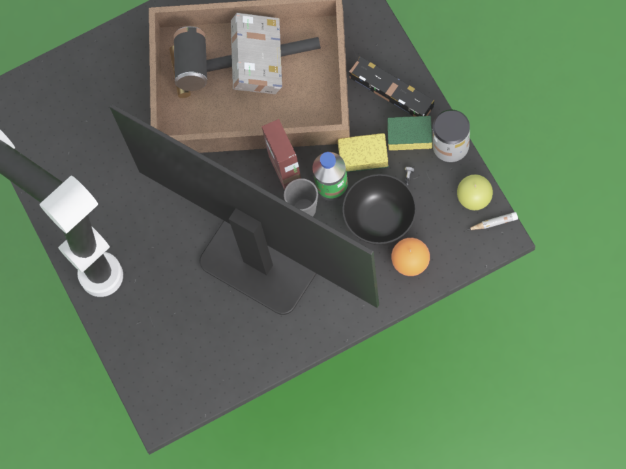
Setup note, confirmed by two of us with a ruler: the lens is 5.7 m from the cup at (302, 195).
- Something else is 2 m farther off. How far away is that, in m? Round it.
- 7.7 m.
